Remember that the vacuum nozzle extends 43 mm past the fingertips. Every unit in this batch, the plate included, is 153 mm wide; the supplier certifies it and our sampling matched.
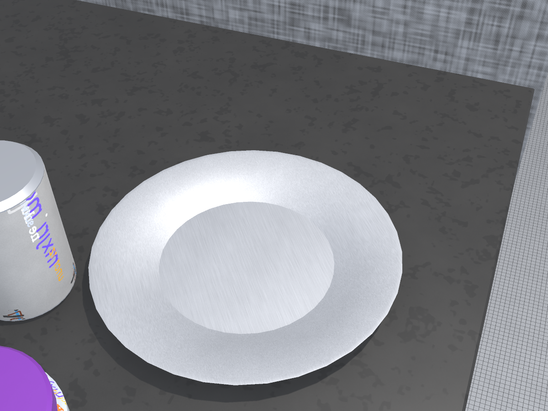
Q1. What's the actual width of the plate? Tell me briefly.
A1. 153 mm wide.

